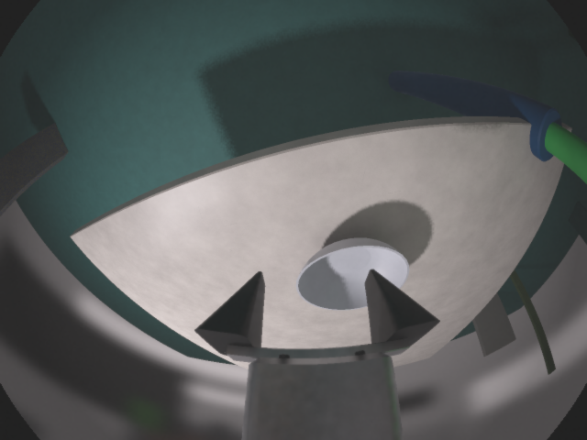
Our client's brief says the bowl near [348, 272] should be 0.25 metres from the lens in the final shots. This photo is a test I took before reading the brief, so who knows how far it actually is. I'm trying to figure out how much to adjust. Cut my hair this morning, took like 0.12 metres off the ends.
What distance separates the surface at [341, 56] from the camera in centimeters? 58.7
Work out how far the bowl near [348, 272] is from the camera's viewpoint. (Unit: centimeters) 32.2
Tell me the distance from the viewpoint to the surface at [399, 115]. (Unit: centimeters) 71.3
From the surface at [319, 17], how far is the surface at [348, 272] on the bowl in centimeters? 82.5
